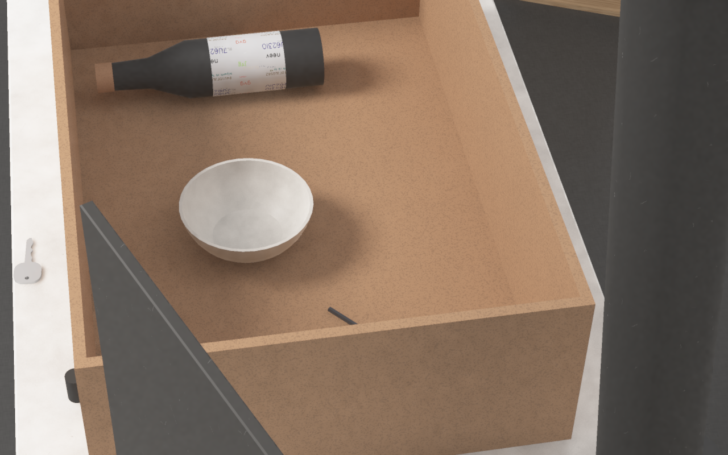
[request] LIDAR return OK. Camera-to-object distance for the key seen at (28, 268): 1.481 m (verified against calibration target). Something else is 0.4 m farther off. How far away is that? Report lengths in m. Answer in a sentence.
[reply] That comes to 1.881 m.
